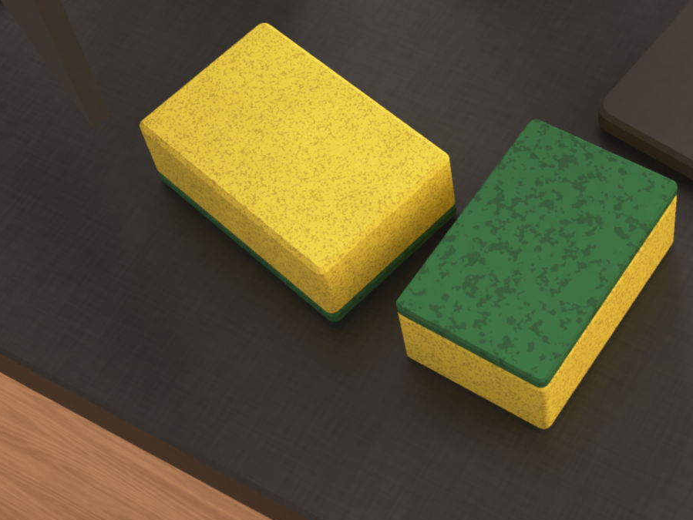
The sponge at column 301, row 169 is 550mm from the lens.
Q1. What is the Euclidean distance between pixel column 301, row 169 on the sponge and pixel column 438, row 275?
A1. 68mm

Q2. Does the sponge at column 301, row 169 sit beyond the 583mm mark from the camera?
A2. no

